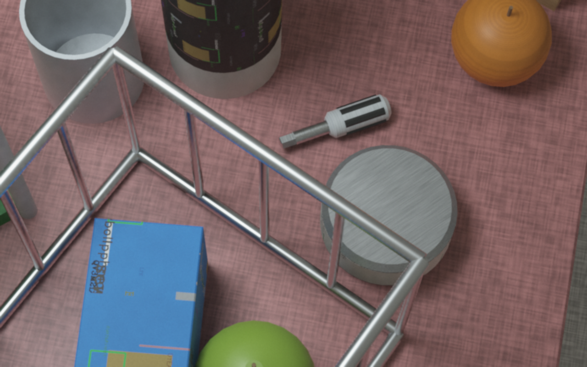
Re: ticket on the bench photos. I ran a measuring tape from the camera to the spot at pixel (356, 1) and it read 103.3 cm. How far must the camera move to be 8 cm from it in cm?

95.3 cm

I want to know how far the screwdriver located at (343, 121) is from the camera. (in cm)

about 97.7 cm

